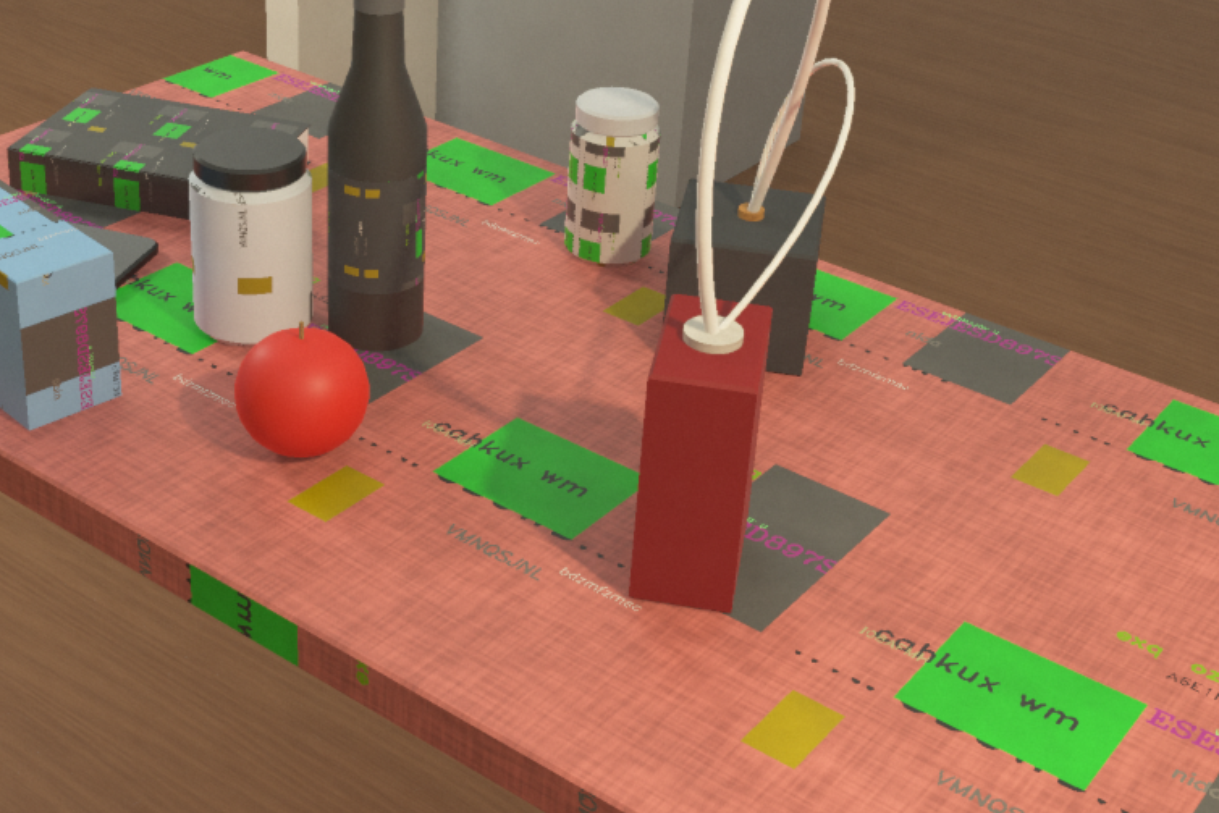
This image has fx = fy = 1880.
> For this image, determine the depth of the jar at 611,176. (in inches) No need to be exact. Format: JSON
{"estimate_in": 49}
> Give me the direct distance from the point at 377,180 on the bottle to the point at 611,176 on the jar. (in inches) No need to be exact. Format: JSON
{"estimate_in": 8}
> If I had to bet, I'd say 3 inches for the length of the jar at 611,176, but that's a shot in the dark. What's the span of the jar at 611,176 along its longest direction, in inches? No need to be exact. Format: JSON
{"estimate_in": 5}
